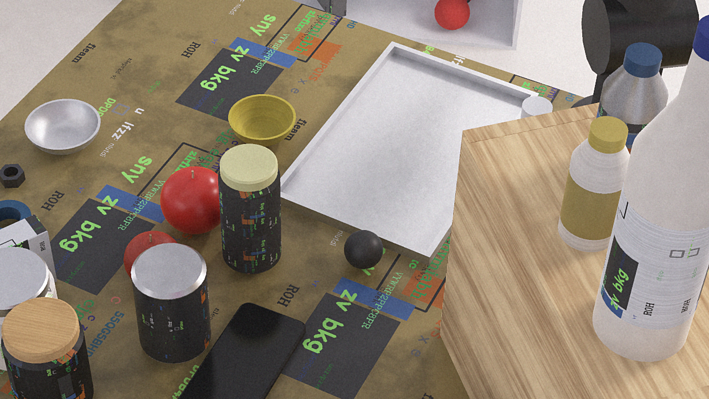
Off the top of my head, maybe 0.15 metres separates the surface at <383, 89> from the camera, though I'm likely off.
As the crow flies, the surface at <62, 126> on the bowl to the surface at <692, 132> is 0.927 metres.
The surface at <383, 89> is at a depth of 1.728 metres.
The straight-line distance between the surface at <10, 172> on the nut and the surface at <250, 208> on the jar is 0.339 metres.
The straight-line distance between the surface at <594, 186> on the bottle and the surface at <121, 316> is 0.579 metres.
